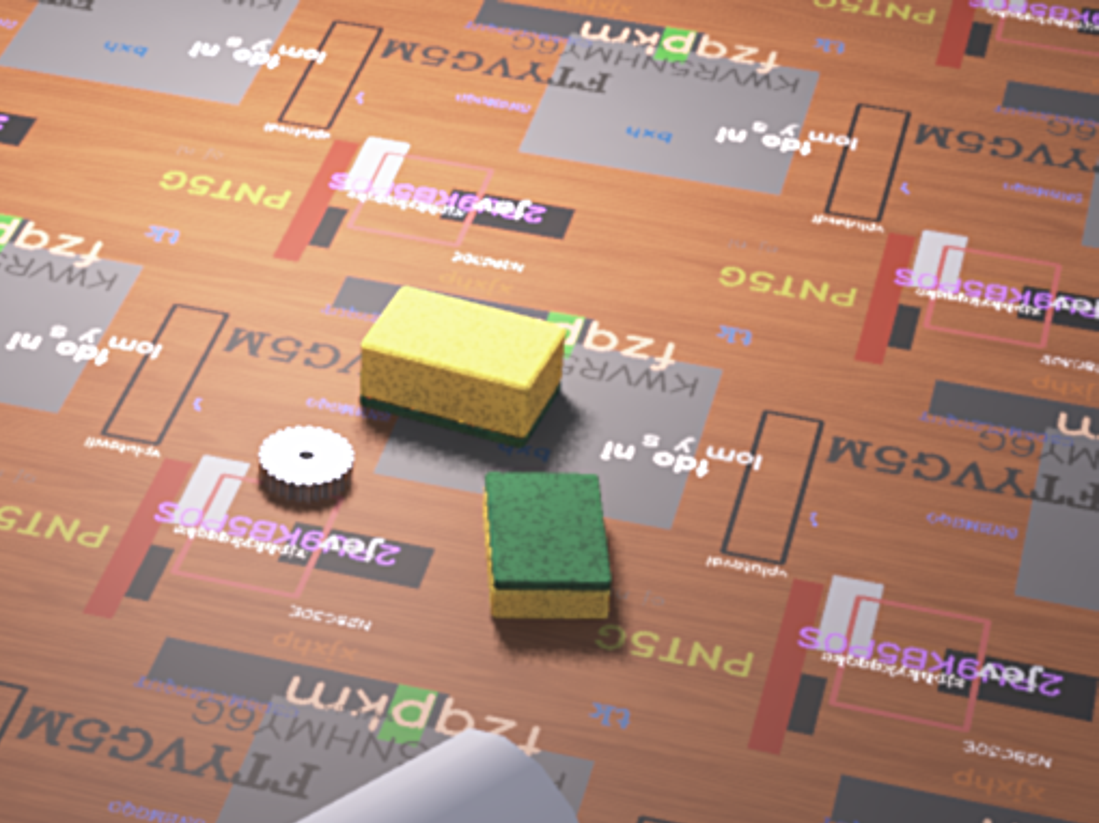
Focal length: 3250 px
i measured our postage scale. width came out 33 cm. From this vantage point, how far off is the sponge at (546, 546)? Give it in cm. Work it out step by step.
Physical span: about 5.8 cm
Opposite edges: (485, 545), (606, 545)
Span in the image = 606 - 485 = 121 px
Distance = focal length * physical span / span in the image = 3250 * 5.8 / 121 = 155.8 cm
